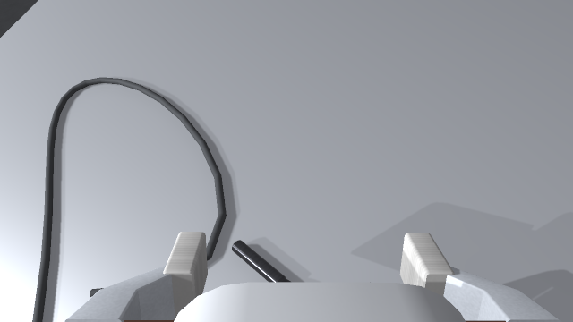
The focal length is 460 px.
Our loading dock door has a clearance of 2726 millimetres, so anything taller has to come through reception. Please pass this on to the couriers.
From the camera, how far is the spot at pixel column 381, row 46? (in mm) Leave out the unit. 265
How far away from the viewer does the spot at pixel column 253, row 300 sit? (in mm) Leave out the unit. 91
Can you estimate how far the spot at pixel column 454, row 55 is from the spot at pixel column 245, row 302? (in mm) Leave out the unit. 208
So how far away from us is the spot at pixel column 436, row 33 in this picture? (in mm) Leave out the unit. 265
